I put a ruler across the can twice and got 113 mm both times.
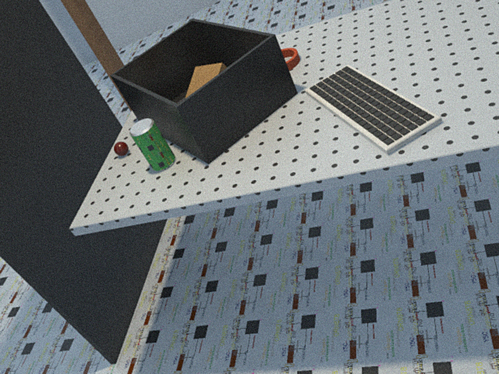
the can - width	113 mm
